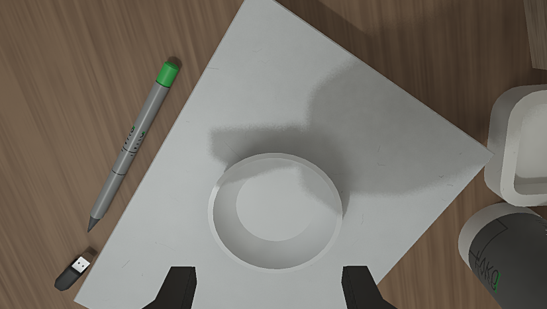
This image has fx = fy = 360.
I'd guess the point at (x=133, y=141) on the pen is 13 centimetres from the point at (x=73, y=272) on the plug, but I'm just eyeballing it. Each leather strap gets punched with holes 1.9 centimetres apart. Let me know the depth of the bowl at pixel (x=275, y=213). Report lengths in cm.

21.6 centimetres

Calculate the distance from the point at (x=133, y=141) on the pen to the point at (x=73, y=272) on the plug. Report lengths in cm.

11 centimetres

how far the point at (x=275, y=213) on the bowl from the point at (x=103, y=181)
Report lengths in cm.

12.3 centimetres

